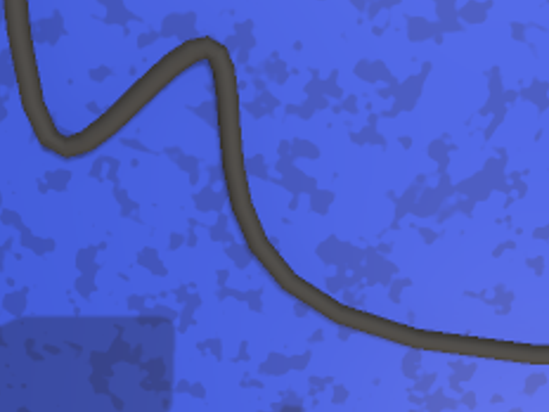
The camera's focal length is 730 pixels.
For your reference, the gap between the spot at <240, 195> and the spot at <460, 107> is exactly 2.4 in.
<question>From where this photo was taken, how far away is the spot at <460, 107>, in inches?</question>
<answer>7.4 in.</answer>
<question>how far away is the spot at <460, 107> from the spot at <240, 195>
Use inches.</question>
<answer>You said it's 2.4 in.</answer>
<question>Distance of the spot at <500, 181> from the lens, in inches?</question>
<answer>The camera is 7.6 in from the spot at <500, 181>.</answer>
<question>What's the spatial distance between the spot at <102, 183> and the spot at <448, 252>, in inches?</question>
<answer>I get 3.8 in.</answer>
